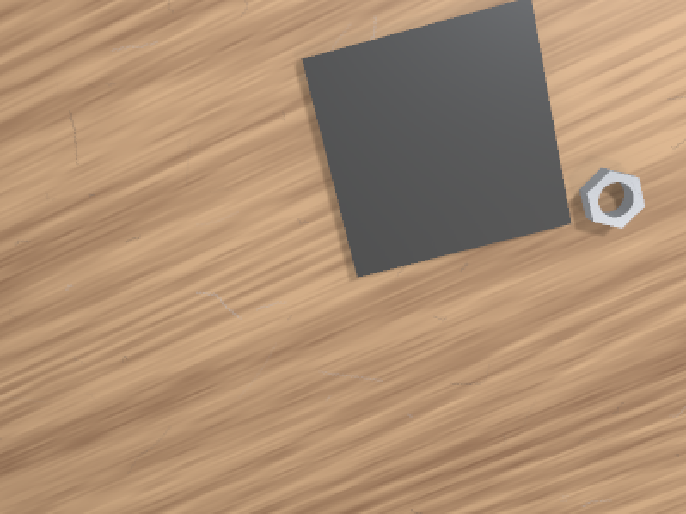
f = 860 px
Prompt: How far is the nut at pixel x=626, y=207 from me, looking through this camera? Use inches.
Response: about 12.8in

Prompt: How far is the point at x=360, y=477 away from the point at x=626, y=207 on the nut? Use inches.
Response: about 5.9in

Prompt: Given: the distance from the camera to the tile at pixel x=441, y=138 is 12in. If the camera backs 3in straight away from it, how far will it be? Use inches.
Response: 15in

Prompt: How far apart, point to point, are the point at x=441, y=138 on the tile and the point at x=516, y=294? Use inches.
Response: about 2.6in

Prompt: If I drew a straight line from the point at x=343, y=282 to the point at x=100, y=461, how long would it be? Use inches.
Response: about 4.7in

